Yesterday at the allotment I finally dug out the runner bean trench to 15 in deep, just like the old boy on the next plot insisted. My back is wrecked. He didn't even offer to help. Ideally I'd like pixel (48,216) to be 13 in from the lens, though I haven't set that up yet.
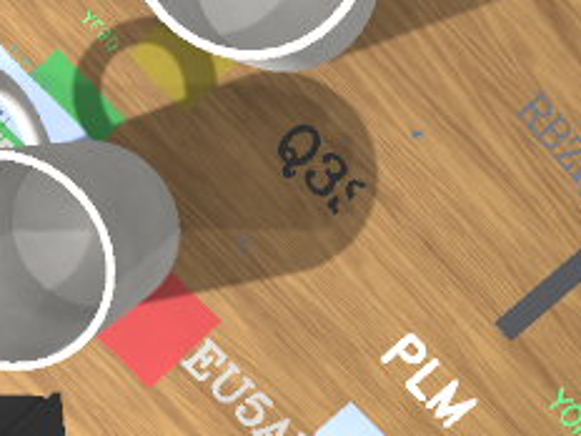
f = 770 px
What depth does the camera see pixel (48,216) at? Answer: 14.6 in
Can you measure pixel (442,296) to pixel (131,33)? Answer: 7.2 in
